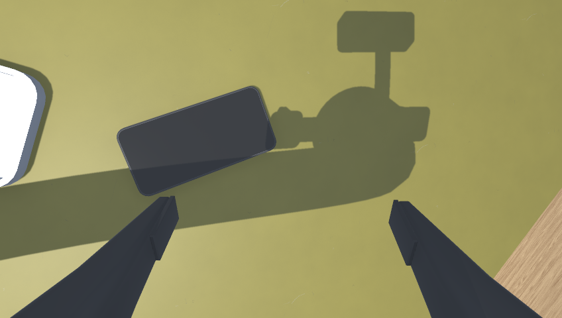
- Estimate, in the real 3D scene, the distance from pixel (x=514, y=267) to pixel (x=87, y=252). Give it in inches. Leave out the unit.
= 71.1
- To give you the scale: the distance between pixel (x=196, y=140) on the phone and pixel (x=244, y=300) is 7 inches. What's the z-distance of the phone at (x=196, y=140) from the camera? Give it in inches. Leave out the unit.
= 12.4
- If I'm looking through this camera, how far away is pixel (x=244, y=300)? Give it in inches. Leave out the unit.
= 13.5
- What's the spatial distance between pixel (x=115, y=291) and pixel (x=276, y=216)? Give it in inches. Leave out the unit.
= 10.2
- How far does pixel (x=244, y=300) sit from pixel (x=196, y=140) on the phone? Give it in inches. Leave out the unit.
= 7
